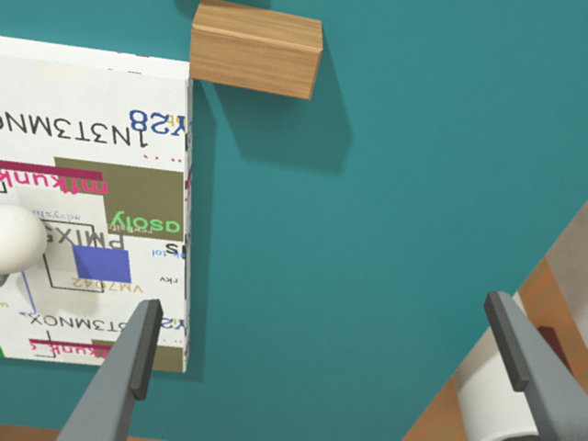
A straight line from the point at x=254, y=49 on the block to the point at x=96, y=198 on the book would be 12.9 cm long.
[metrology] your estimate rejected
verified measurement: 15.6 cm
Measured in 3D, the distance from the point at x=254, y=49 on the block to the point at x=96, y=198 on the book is 15.6 cm.
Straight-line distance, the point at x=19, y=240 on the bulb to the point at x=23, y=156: 5.1 cm.
